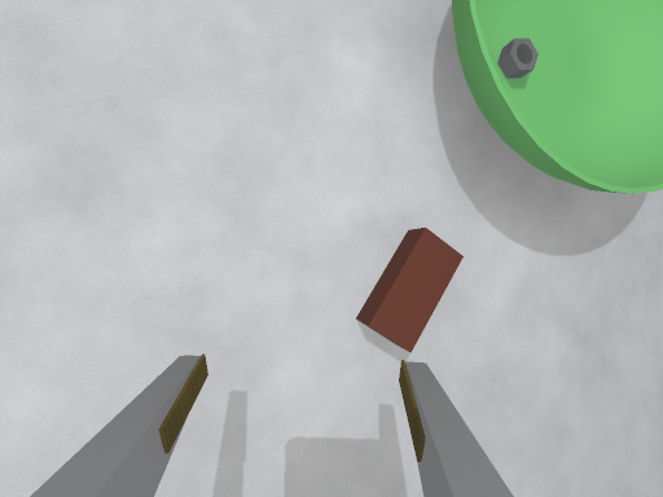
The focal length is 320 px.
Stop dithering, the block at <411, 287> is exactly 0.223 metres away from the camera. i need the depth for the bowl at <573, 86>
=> 0.296 metres
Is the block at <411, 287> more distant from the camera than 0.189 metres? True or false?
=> True
